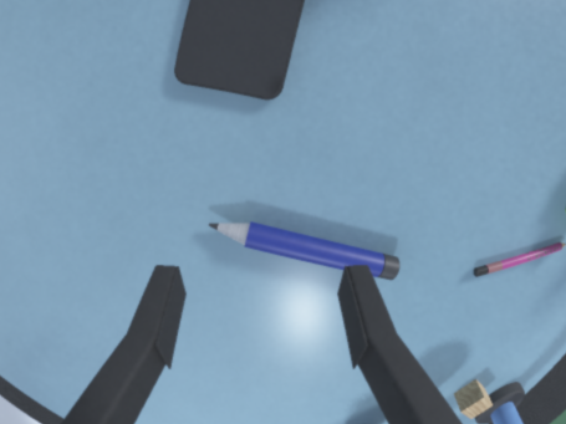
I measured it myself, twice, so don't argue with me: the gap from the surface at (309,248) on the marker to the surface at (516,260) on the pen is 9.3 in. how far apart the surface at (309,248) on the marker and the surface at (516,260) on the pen 9.3 in
